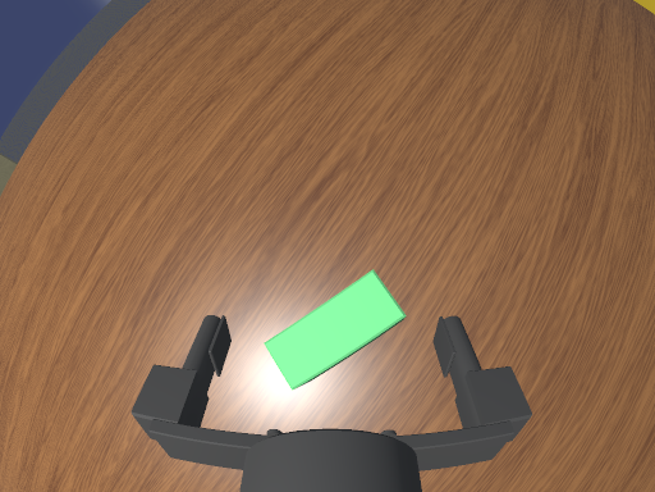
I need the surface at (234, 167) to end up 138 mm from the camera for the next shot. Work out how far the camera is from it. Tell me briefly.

About 248 mm from the camera.

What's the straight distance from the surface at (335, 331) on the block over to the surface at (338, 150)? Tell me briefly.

The distance is about 135 mm.

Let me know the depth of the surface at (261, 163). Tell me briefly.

It's roughly 243 mm from the lens.

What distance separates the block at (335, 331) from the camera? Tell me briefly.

Its depth is about 157 mm.

